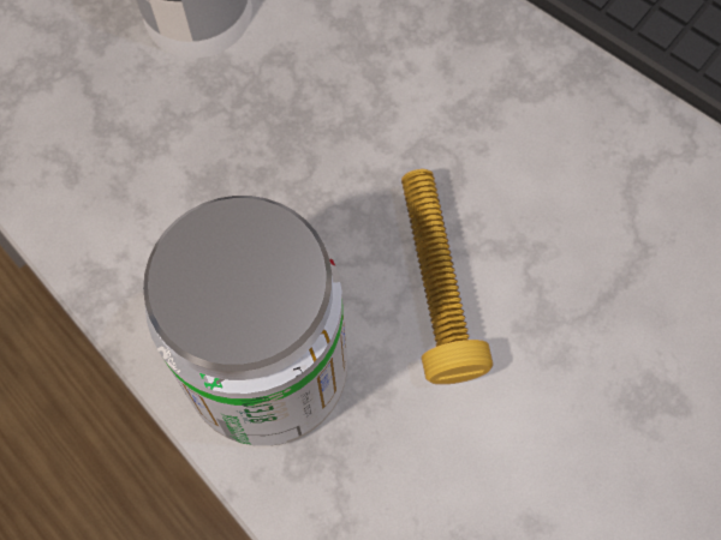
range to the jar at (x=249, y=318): 38 cm.
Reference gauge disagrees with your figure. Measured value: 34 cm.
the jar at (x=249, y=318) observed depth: 34 cm.
